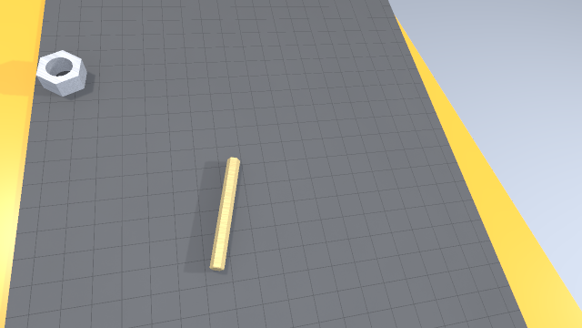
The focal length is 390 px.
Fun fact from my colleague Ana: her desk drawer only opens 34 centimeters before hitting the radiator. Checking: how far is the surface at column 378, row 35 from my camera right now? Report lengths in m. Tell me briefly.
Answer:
Close to 0.348 m.
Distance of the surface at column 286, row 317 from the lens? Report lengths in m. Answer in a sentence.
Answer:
It's about 0.225 m away.
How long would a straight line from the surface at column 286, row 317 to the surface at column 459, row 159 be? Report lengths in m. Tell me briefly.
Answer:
Just about 0.175 m.
